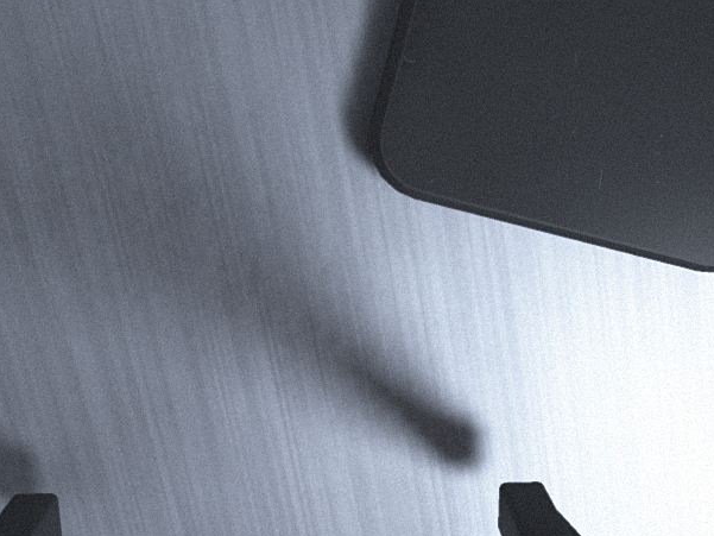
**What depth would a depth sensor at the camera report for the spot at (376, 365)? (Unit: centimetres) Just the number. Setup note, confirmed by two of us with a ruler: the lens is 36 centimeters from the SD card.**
15.4

